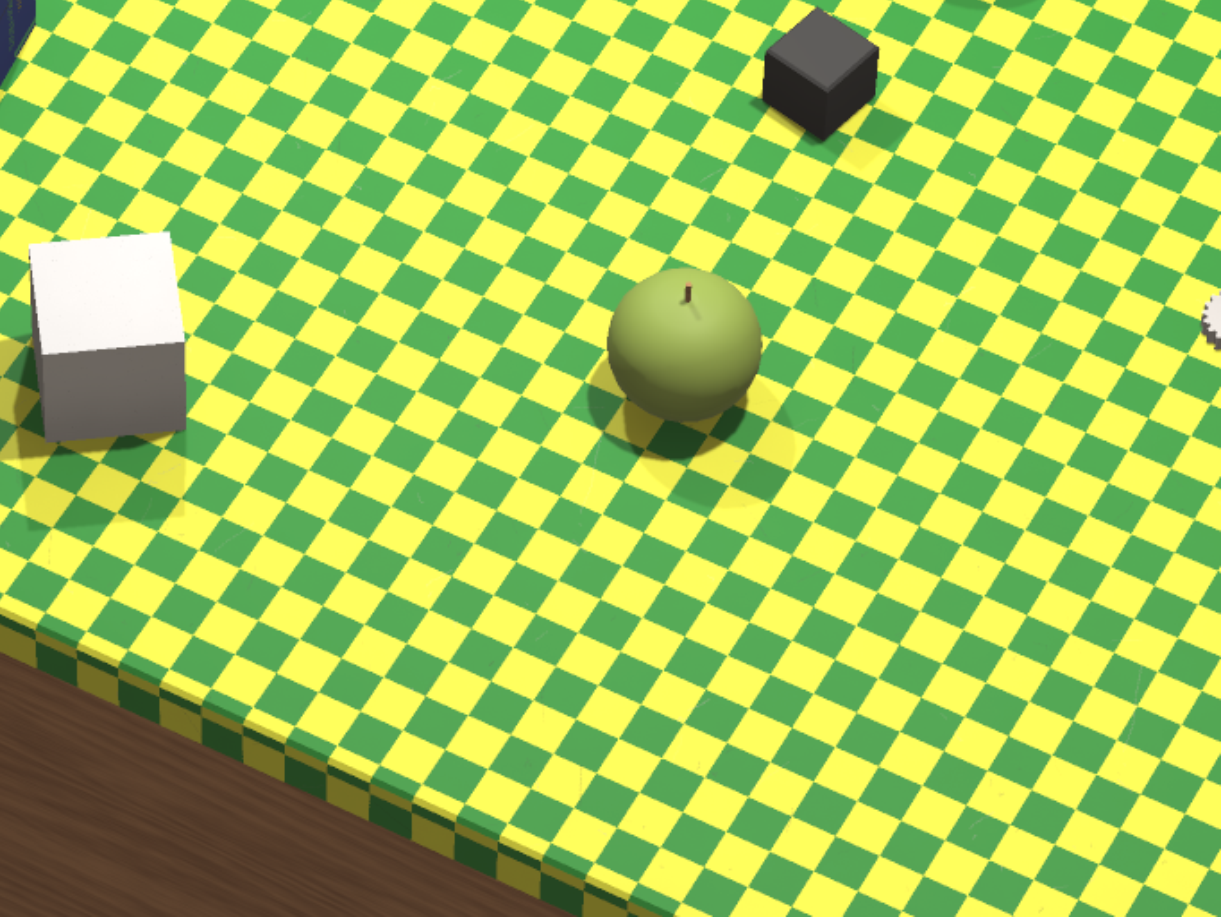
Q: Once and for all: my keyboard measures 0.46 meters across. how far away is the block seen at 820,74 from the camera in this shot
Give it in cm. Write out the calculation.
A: Real size ≈ 4.6 cm
Edge pixels: (775, 43), (865, 103)
Size in the image = √((865 − 775)² + (103 − 43)²) = 108 px
Focal length ≈ 7530 px
Distance from the camera = focal length × real size / size in the image = 7530 × 4.6 / 108 = 320.7 cm
